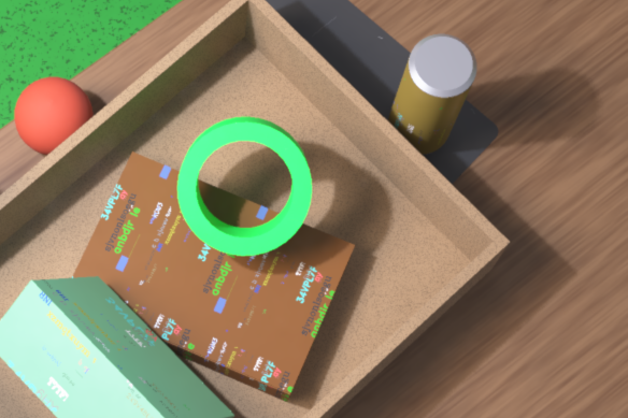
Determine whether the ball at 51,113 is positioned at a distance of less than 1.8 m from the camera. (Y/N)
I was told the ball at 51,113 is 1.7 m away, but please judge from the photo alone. Y
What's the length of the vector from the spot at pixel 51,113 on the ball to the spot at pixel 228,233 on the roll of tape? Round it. roughly 0.2 m
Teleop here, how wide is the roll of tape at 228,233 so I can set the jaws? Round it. roughly 0.1 m
